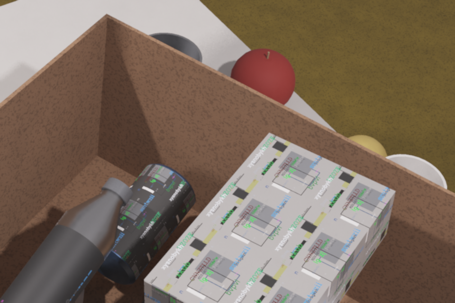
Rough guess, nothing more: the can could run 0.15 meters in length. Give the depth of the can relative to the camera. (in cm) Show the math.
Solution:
Real size ≈ 13.4 cm
Opposite edges: (102, 274), (179, 173)
Size in the image = sqrt((179 - 102)^2 + (274 - 173)^2) = 127 px
Focal length ≈ 1130 px
Depth = focal length * real size / size in the image = 1130 * 13.4 / 127 = 119.2 cm
